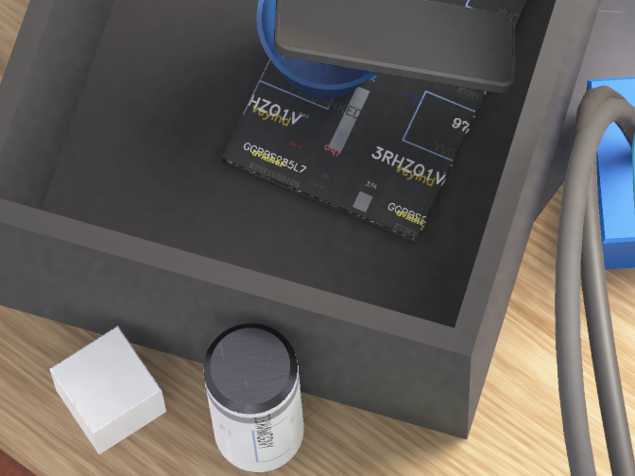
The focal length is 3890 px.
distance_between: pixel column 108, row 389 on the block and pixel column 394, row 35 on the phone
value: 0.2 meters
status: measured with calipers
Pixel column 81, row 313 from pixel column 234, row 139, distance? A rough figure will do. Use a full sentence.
A straight line from pixel column 81, row 313 to pixel column 234, row 139 would be 0.1 meters long.
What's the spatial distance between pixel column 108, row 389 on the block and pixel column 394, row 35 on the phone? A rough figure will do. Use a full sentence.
In the real scene, pixel column 108, row 389 on the block and pixel column 394, row 35 on the phone are separated by 0.2 meters, point to point.
